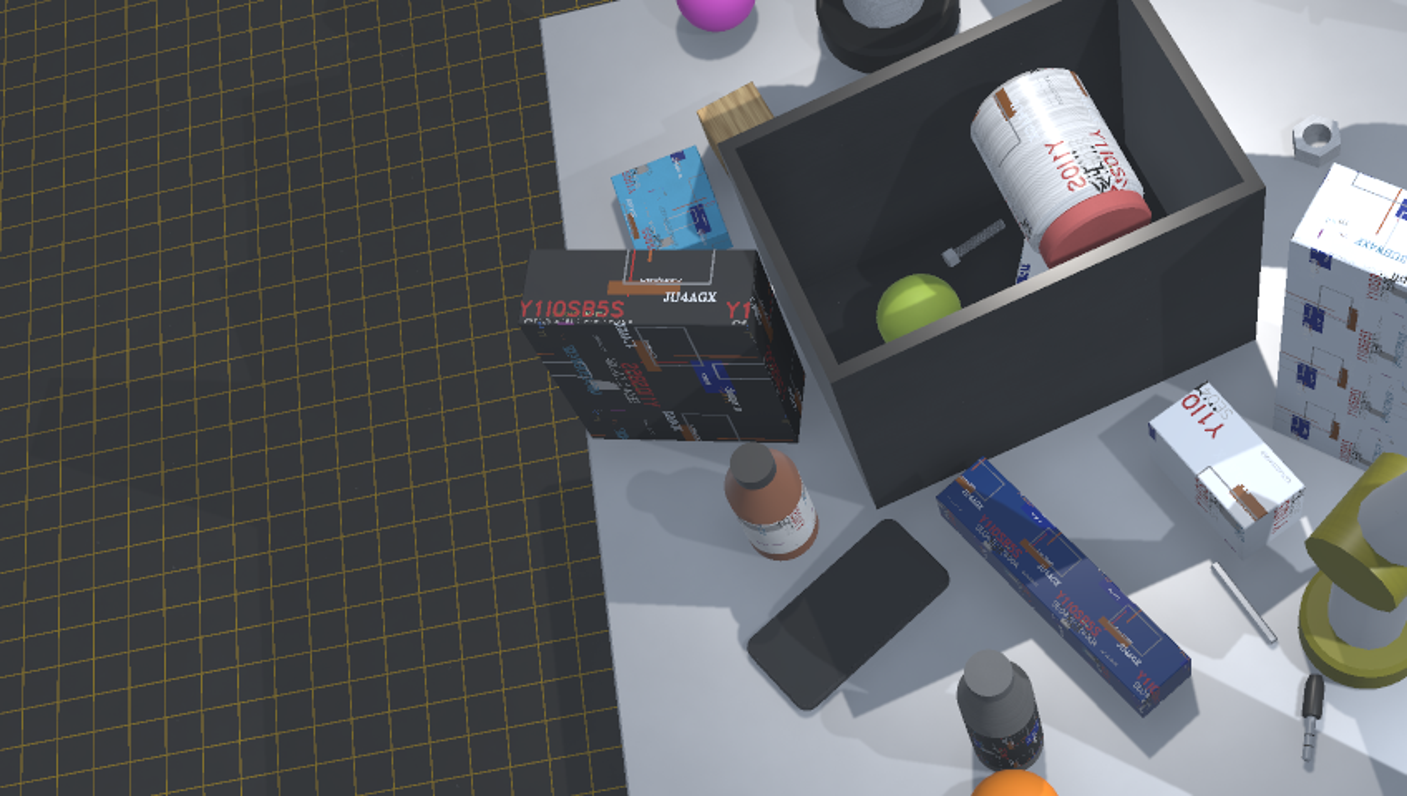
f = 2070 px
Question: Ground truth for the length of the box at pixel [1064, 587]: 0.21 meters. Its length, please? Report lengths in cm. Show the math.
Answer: Real size ≈ 21.0 cm (your figure)
Answer: 21.0 cm
